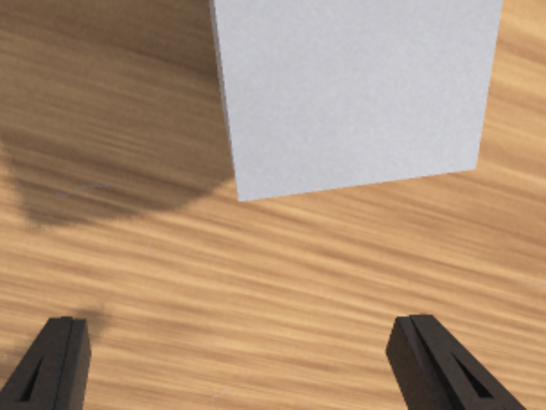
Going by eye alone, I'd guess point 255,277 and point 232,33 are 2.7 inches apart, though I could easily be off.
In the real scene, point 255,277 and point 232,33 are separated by 3.6 inches, point to point.
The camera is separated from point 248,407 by 7.2 inches.
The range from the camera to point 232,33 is 3 inches.
